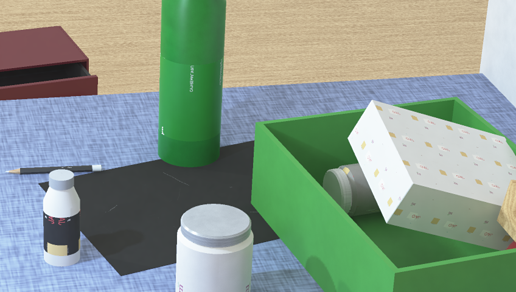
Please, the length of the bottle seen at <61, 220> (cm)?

12 cm

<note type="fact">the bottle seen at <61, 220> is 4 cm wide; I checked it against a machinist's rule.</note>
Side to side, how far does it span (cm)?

4 cm

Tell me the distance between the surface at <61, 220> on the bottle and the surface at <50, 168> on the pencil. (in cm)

23 cm

